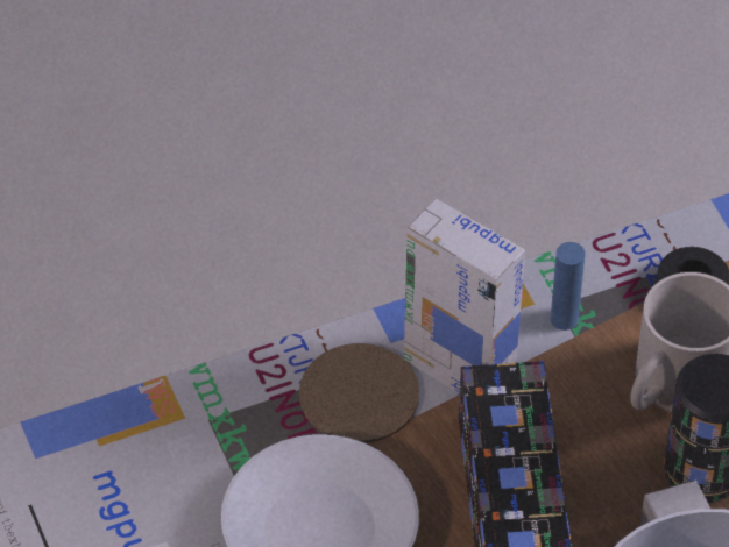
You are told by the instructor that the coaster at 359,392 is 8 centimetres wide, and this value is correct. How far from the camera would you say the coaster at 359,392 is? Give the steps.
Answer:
Real size ≈ 8.0 cm (given)
Opposite edges: (302, 379), (417, 404)
Apparent size = sqrt((417 - 302)^2 + (404 - 379)^2) = 118 px
Focal length ≈ 3060 px
Depth = focal length * real size / apparent size = 3060 * 8.0 / 118 = 207.5 cm
